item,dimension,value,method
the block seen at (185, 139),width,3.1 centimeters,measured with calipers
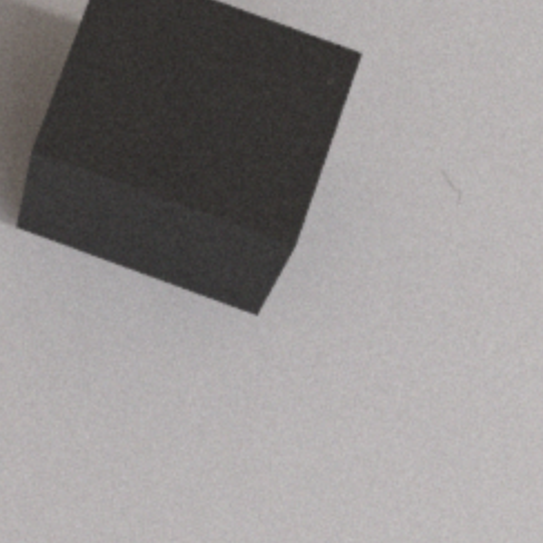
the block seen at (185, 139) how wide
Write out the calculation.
Physical size ≈ 3.1 cm, as given
No estimate is needed, so the answer is 3.1 cm.
